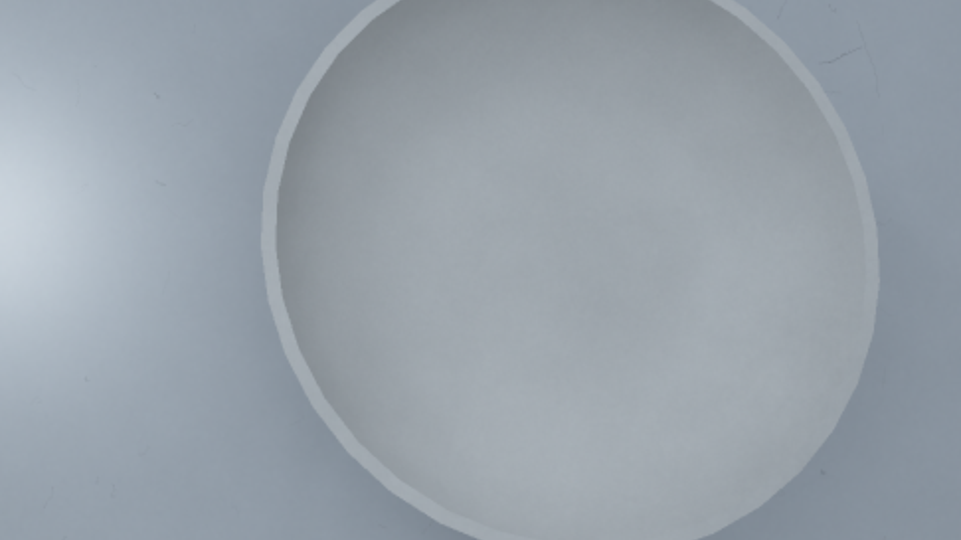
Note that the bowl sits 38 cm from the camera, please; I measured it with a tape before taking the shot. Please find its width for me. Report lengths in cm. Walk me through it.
Distance from the camera = 38.0 cm (given)
Edges: (346, 27), (793, 474)
Size in pixels = sqrt((793 - 346)^2 + (474 - 27)^2) = 632 px
Focal length ≈ 1530 px
Physical size = distance from the camera * size in pixels / focal length = 38.0 * 632 / 1530 = 15.7 cm
